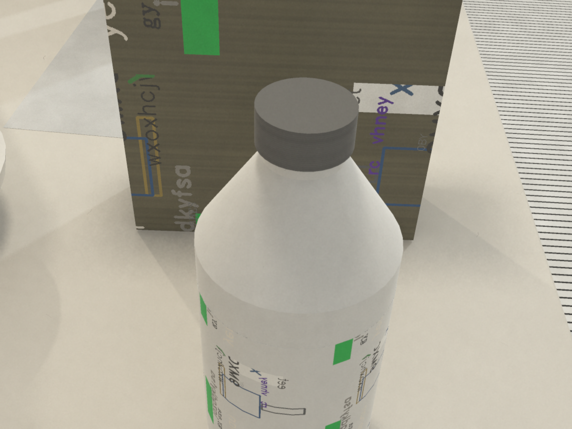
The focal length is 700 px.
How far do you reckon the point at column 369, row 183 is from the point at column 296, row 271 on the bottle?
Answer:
4.1 cm
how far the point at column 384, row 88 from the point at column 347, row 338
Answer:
15.8 cm
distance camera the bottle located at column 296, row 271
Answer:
20.6 cm
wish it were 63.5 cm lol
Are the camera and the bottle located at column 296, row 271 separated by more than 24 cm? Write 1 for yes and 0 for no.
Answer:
0
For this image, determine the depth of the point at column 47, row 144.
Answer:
46.6 cm
